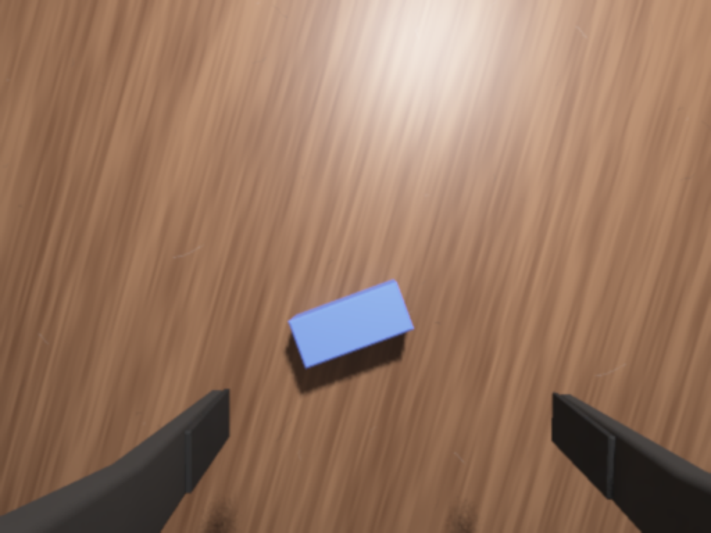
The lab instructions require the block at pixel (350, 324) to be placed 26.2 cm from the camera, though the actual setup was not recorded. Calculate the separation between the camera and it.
roughly 25.4 cm
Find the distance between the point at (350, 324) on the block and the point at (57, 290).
roughly 17.4 cm
